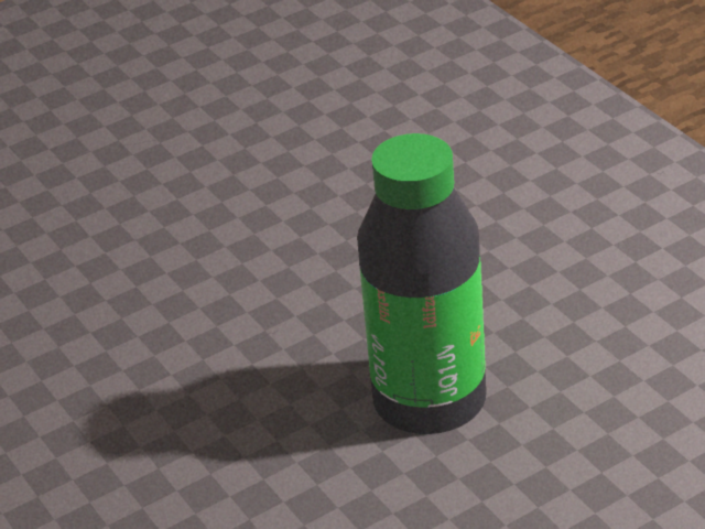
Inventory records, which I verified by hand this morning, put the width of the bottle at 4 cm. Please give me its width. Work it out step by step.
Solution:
Real size ~ 4.0 cm (as stated)
There's nothing to calculate: the width is 4.0 cm.
